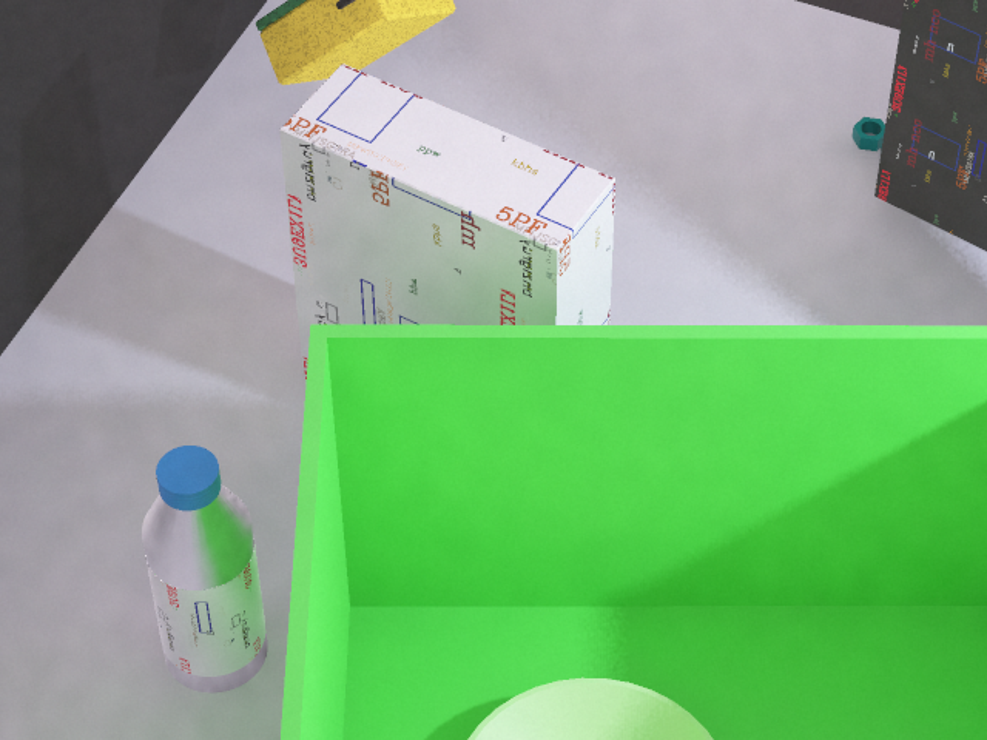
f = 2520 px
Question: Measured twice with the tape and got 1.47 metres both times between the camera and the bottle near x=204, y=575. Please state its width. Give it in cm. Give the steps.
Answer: Depth ≈ 147.0 cm (from the question)
Edge pixels: (150, 577), (256, 559)
Size in pixels = √((256 - 150)² + (577 - 559)²) = 108 px
Physical size = depth · size in pixels / focal length = 147.0 · 108 / 2520 = 6.3 cm
